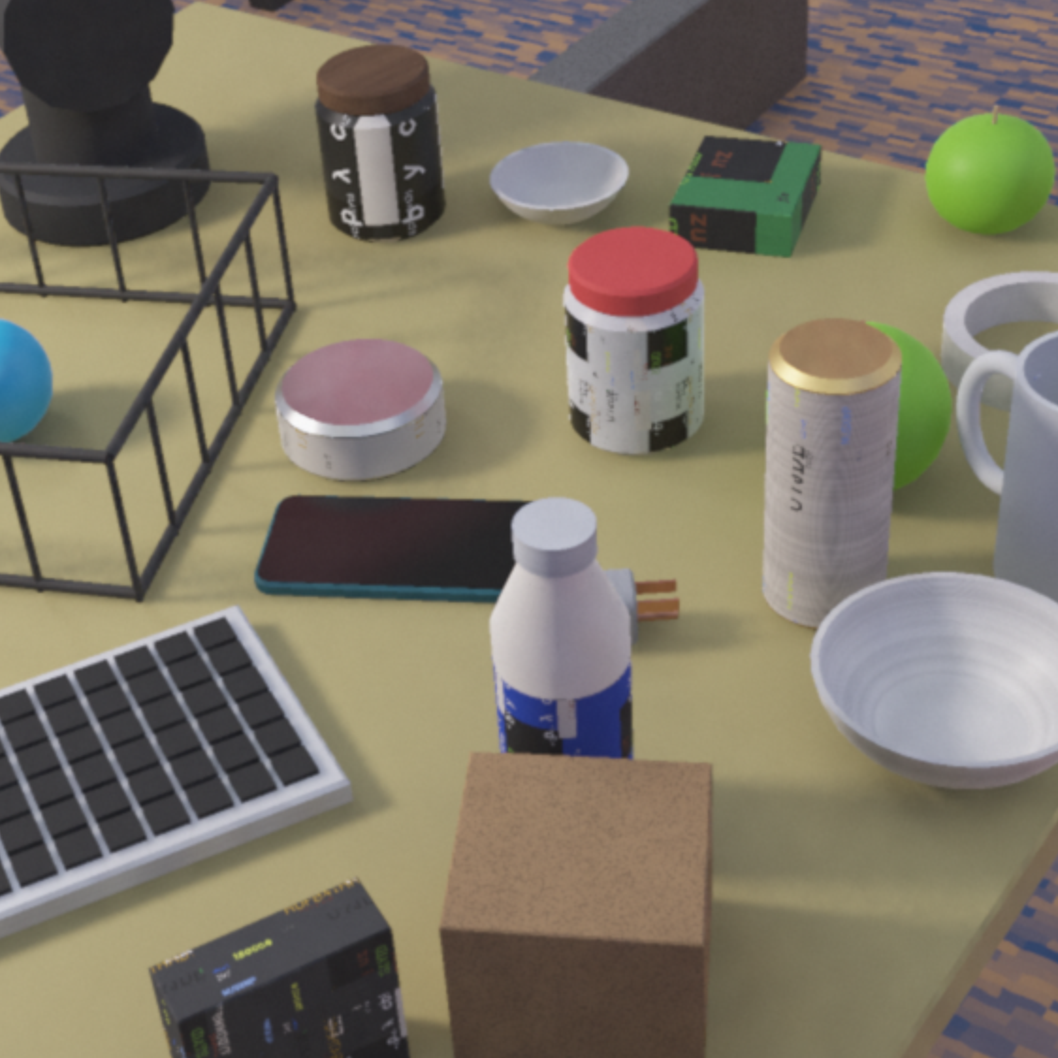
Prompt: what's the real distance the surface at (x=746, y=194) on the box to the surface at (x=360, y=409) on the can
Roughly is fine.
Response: around 0.29 m

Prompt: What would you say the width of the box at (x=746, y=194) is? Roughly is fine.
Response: around 0.08 m

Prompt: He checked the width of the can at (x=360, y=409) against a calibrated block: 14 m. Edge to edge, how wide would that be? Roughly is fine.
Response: 14 m can't be right. It looks like about 0.08 m.

